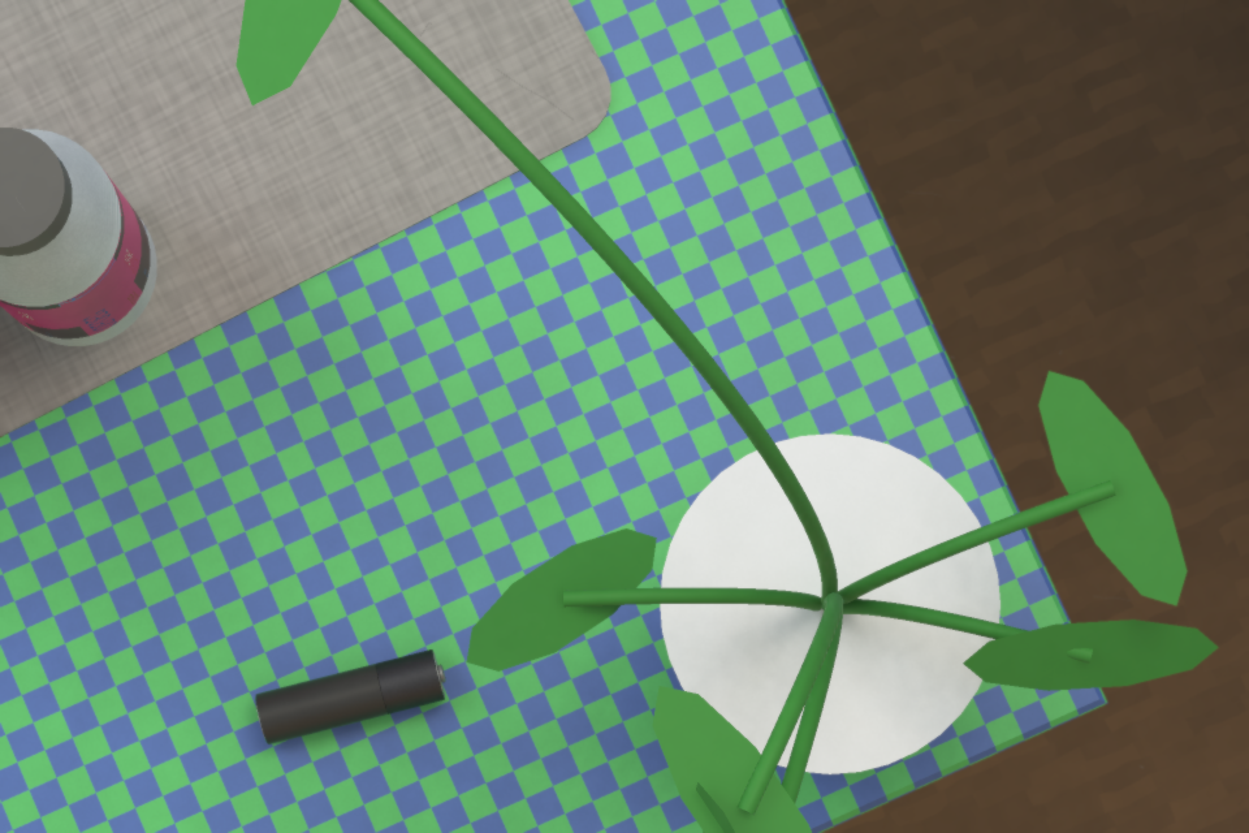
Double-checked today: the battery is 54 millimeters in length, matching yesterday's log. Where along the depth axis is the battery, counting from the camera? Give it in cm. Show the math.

Actual size ≈ 5.4 cm (as stated)
Edge pixels: (259, 720), (443, 673)
Size in the image = √((443 − 259)² + (720 − 673)²) = 190 px
Focal length ≈ 3680 px
Depth = focal length × actual size ÷ size in the image = 3680 × 5.4 ÷ 190 = 104.6 cm
